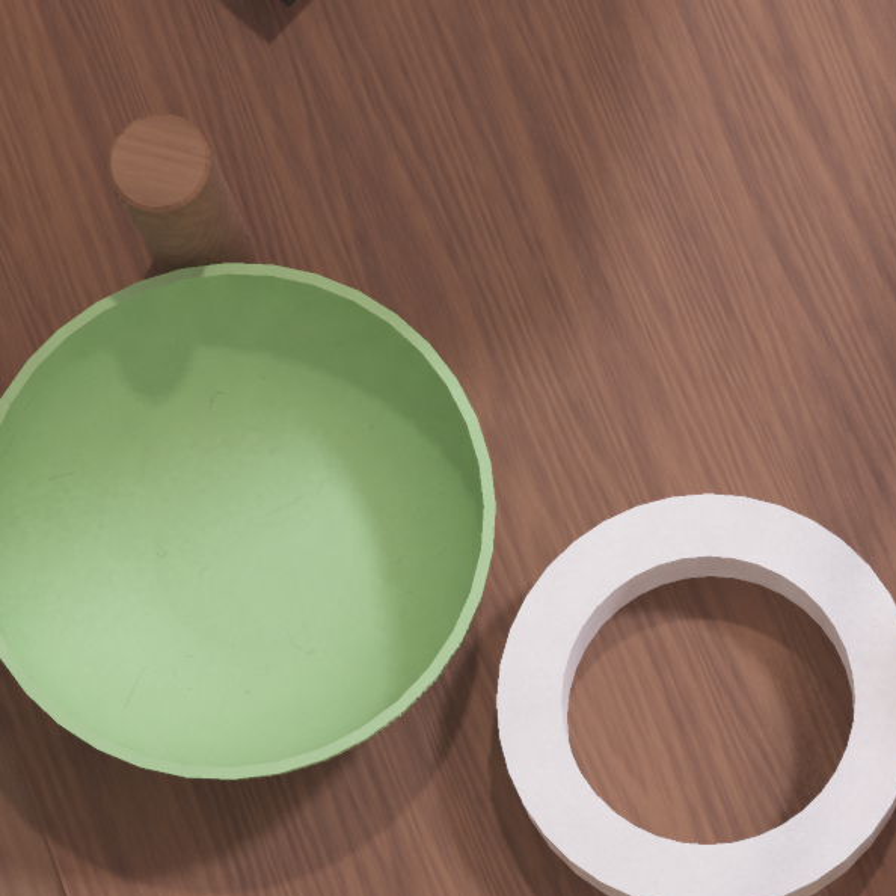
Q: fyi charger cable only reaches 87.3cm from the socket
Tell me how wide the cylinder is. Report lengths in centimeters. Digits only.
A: 2.5
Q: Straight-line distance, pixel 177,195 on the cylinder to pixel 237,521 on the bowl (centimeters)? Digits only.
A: 10.1
